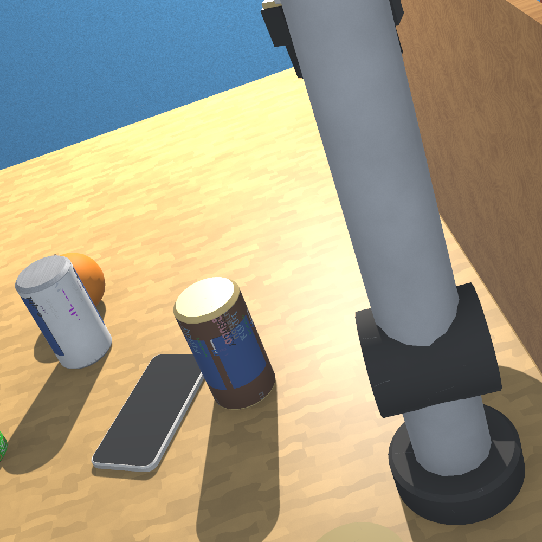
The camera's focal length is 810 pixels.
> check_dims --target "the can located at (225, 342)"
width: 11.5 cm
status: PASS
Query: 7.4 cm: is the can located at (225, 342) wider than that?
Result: yes
